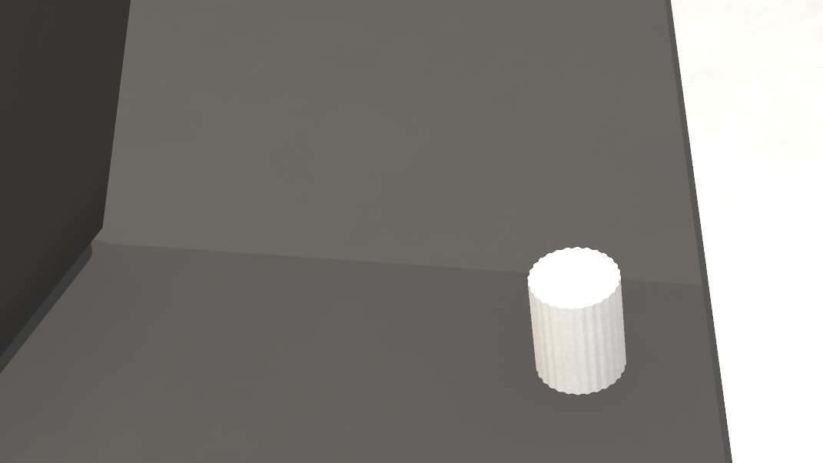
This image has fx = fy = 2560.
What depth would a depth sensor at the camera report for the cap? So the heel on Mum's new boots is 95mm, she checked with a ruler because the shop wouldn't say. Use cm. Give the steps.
Actual size ≈ 3.8 cm
Opposite edges: (571, 248), (582, 393)
Size in pixels = √((582 − 571)² + (393 − 248)²) = 145 px
Depth = focal length × actual size ÷ size in pixels = 2560 × 3.8 ÷ 145 = 67.1 cm
